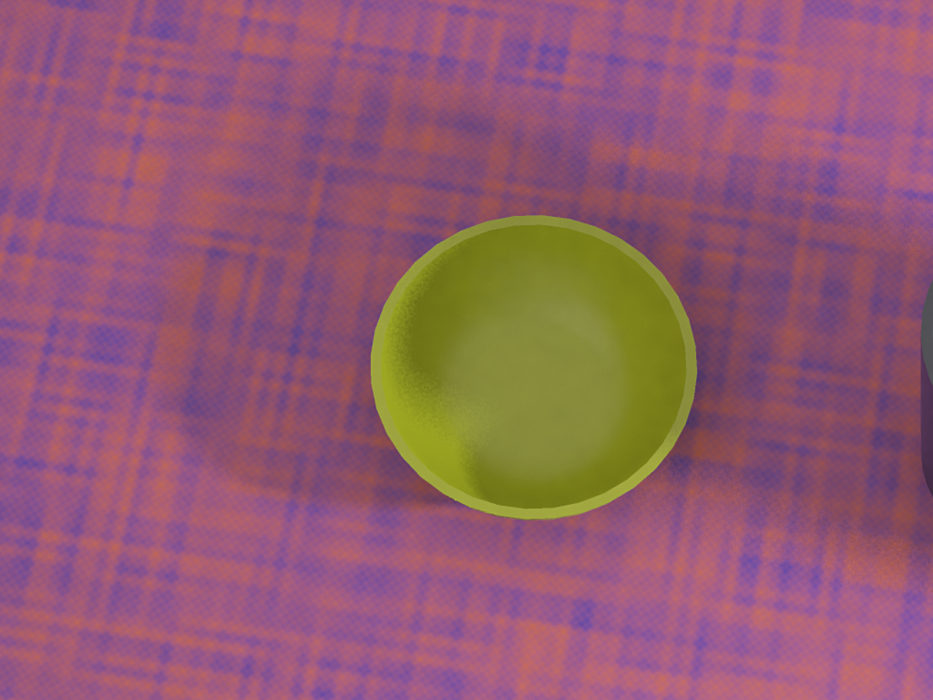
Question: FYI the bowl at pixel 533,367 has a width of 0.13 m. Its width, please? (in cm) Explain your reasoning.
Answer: True span = 13.0 cm (given)
So the width is 13.0 cm.
